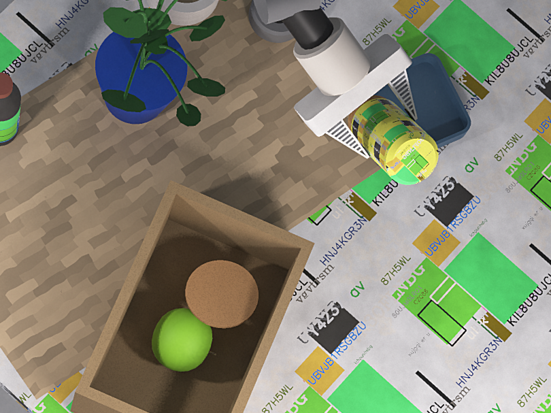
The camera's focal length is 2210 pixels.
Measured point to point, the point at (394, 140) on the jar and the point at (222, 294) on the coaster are 0.4 m apart.
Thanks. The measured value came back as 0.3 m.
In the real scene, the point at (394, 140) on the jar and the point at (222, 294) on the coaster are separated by 0.3 m, point to point.
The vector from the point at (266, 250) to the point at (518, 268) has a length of 0.3 m.
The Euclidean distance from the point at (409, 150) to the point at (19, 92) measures 0.4 m.
